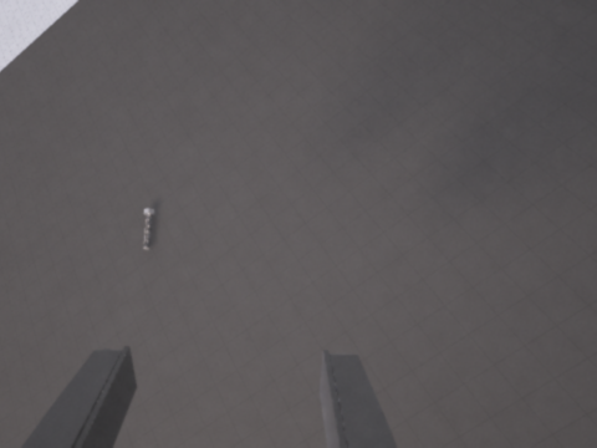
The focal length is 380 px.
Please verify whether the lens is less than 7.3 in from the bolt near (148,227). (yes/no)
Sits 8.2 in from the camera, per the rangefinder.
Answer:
no
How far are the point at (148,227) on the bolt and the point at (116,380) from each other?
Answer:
approx. 5 in
